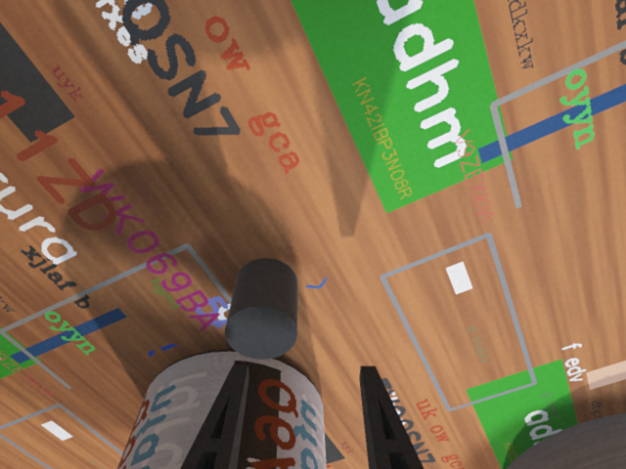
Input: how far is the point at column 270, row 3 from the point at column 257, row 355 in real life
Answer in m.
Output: Approx. 0.098 m
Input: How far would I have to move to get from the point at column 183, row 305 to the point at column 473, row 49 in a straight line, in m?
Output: Approx. 0.122 m
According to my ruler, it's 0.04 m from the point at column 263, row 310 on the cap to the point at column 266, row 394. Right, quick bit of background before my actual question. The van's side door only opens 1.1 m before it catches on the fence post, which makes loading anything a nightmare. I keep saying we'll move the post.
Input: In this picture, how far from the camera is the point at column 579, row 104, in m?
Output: Approx. 0.111 m
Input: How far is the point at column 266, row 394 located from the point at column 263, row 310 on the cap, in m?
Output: 0.04 m
